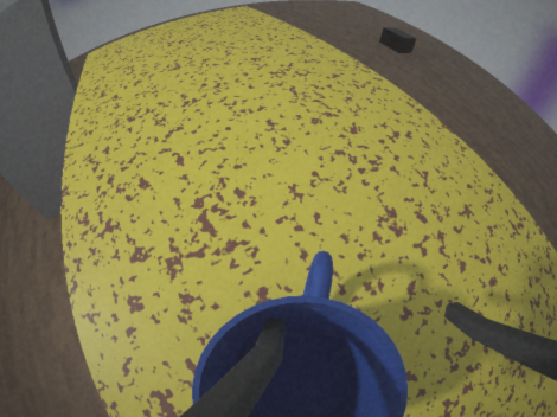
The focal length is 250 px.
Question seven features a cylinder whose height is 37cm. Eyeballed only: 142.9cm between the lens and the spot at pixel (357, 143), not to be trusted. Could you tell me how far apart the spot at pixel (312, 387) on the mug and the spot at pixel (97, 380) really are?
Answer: 18cm
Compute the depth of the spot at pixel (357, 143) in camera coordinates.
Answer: 28.3cm
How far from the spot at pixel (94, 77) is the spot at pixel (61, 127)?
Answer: 65.4cm
